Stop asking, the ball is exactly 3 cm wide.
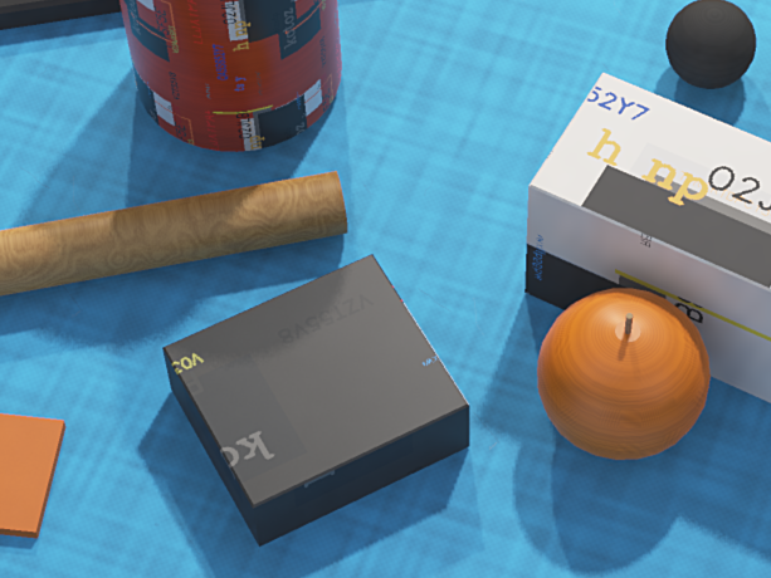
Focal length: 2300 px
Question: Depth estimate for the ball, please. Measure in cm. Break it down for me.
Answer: True size ≈ 3.0 cm (your figure)
Edges: (678, 75), (742, 11)
Size in pixels = √((742 − 678)² + (75 − 11)²) = 91 px
Distance = focal length × true size / size in pixels = 2300 × 3.0 / 91 = 75.8 cm
